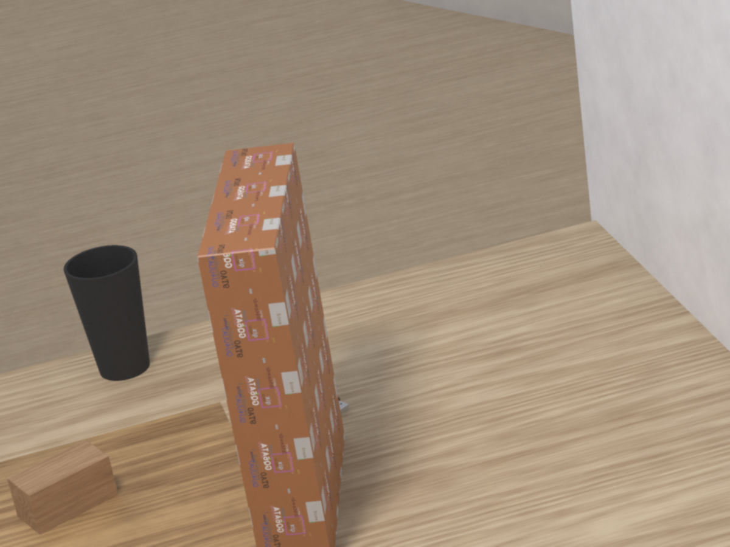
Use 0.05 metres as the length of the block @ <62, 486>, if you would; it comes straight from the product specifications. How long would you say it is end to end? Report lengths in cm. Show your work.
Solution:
Real span = 5.0 cm, as given
Answer: 5.0 cm
